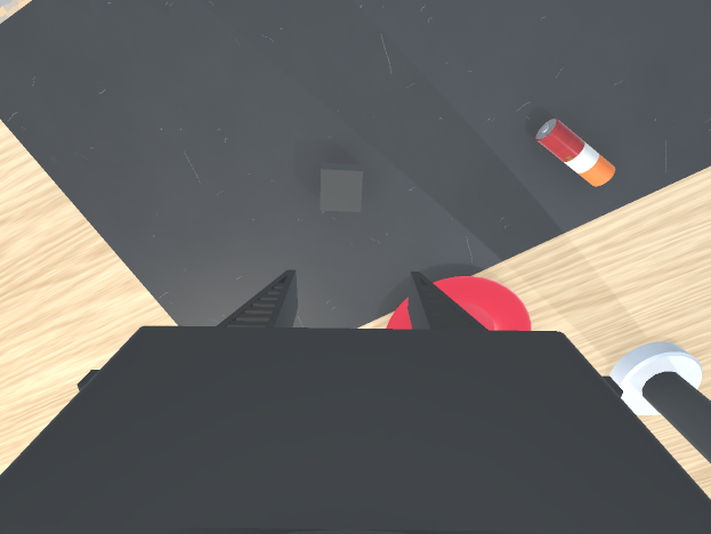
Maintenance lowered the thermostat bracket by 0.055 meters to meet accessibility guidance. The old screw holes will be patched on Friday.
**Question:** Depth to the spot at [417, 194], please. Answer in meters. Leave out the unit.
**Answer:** 0.331

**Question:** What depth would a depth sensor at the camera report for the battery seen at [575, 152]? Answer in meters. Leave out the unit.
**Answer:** 0.299

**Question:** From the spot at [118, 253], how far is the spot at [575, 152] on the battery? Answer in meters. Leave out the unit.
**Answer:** 0.412

